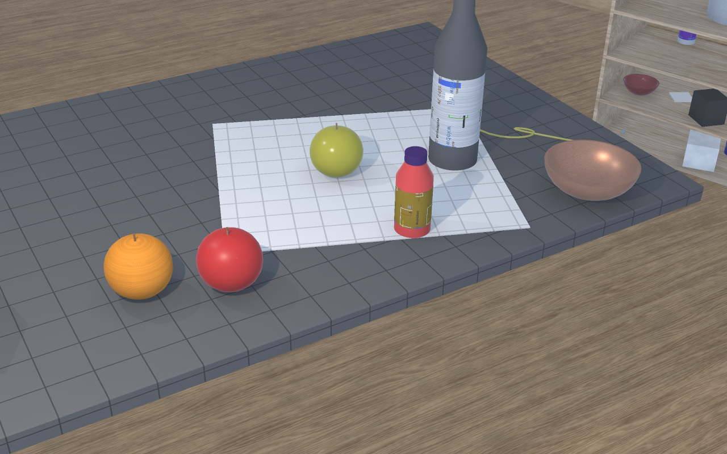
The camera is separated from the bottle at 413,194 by 127.1 cm.
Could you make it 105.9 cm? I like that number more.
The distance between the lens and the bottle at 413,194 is 127.1 cm.
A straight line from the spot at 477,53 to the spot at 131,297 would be 58.9 cm long.
